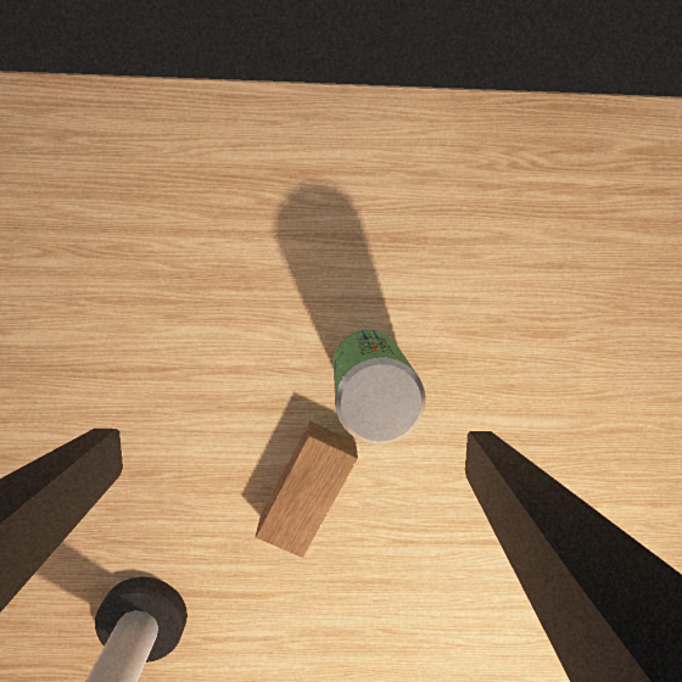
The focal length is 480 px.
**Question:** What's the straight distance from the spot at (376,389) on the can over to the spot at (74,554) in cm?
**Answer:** 38.7

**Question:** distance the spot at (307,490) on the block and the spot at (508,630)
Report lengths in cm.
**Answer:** 29.3

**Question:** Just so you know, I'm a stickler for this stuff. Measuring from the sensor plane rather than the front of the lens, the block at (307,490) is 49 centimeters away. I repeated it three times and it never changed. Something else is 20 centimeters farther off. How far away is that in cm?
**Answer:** 69

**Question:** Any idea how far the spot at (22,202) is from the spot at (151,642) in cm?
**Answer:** 47.8

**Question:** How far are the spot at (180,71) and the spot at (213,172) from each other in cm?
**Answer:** 89.4

